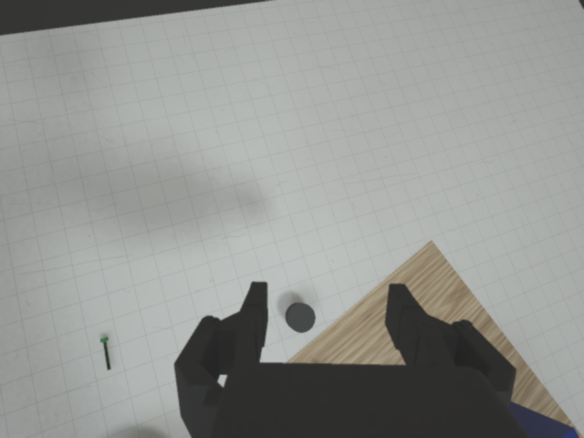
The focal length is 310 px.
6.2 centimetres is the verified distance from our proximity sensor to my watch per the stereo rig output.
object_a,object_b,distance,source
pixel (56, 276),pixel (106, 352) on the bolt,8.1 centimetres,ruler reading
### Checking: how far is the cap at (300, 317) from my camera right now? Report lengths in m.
0.28 m

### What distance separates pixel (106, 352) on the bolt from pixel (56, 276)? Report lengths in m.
0.081 m

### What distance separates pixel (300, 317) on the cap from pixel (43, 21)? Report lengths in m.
1.609 m

